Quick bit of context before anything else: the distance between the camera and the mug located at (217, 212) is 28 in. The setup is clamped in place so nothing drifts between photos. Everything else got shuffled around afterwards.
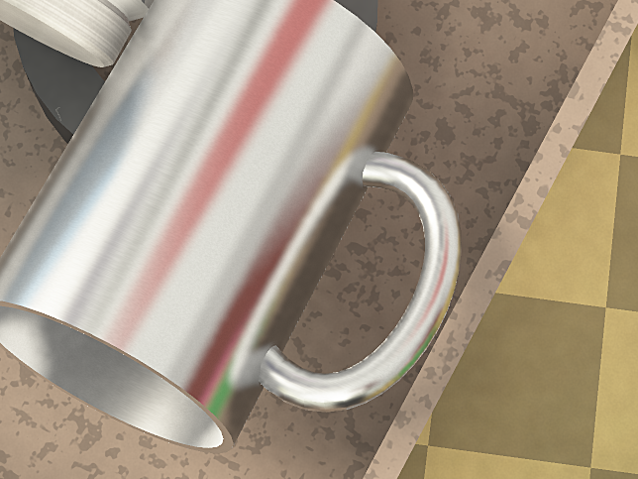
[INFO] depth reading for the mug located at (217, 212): 28 in
